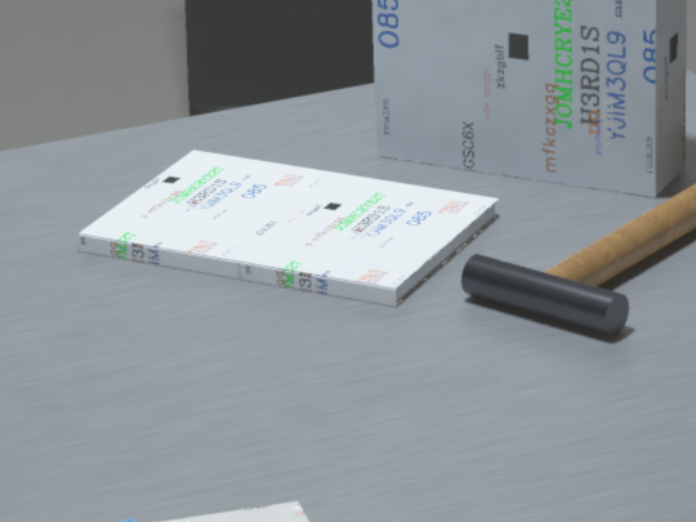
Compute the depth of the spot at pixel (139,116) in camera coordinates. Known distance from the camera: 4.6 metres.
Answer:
4.6 metres
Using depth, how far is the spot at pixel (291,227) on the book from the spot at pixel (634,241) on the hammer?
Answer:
0.21 metres
